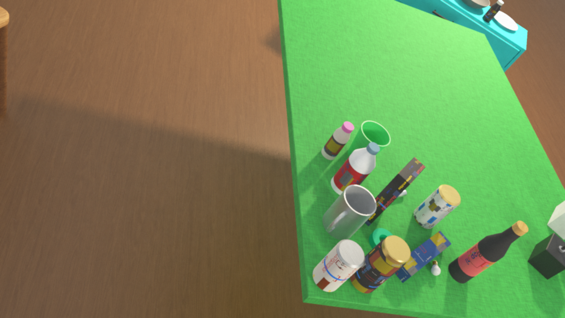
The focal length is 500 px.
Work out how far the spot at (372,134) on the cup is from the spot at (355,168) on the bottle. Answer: Just about 8.5 inches.
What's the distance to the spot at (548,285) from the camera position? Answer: Its depth is about 55.3 inches.
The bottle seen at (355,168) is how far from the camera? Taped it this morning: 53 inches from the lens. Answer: That's 53 inches.
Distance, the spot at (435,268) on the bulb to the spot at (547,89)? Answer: 148 inches
